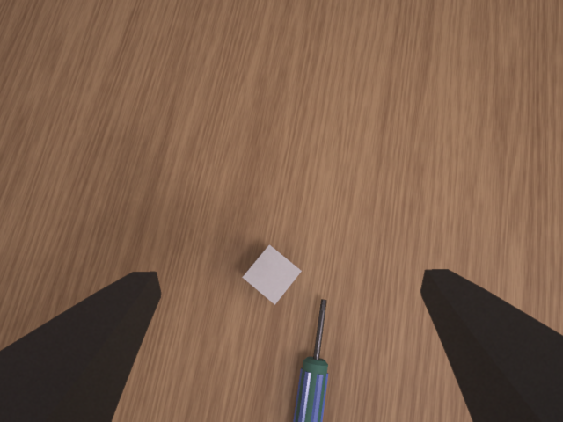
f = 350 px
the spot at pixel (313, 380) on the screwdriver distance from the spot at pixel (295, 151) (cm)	21.7
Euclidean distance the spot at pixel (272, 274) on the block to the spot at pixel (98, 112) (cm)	25.3
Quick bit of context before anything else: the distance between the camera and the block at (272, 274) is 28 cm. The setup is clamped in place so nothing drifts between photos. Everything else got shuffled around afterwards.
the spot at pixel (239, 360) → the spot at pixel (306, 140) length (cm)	20.9
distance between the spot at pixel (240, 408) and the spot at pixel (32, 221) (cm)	24.7
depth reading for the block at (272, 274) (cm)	28
